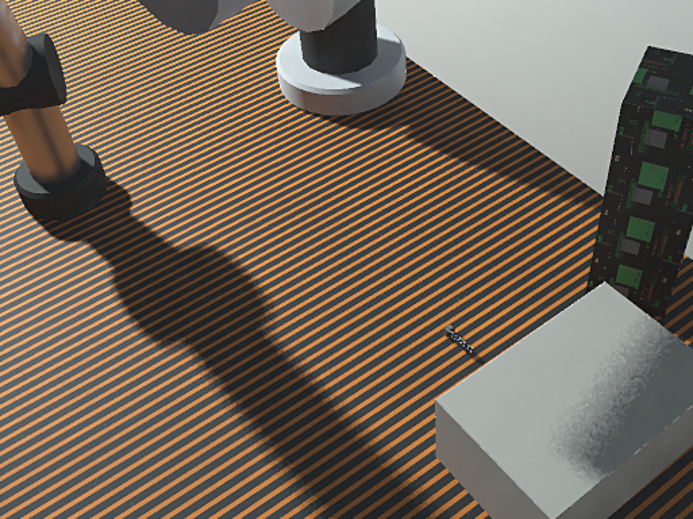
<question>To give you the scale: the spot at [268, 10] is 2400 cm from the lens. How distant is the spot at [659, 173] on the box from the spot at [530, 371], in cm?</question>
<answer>16.8 cm</answer>
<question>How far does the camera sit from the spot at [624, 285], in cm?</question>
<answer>67.9 cm</answer>
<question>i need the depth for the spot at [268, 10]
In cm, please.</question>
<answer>Roughly 105.6 cm. The 2400 cm figure must have the wrong number or unit.</answer>
